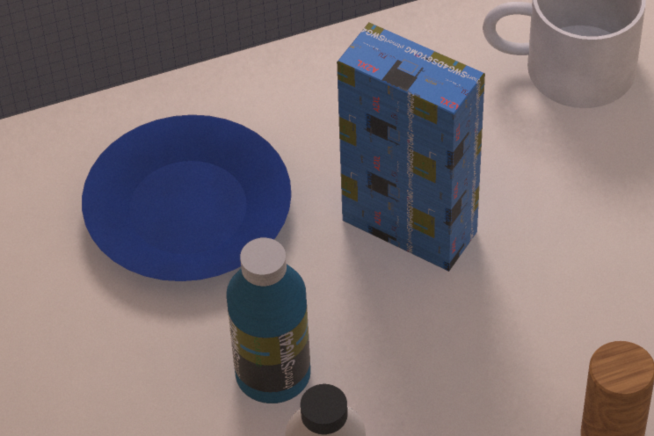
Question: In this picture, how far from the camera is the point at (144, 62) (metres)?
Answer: Approx. 2.07 m

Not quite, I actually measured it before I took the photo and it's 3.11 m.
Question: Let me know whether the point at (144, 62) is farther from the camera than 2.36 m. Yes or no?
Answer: Yes

